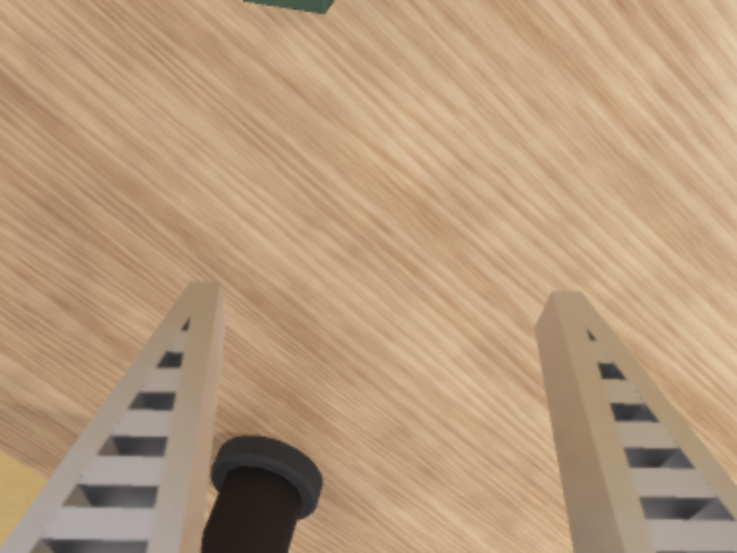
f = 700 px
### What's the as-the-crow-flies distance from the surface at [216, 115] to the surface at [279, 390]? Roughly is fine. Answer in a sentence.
The segment joining the surface at [216, 115] and the surface at [279, 390] has a length of 22 cm.

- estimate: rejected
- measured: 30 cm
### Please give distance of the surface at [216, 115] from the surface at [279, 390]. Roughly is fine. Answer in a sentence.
The 3D distance between the surface at [216, 115] and the surface at [279, 390] comes to 30 cm.

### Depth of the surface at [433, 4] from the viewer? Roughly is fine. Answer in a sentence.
The depth of the surface at [433, 4] is 42 cm.

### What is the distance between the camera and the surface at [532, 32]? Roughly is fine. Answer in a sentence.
The camera is separated from the surface at [532, 32] by 42 cm.

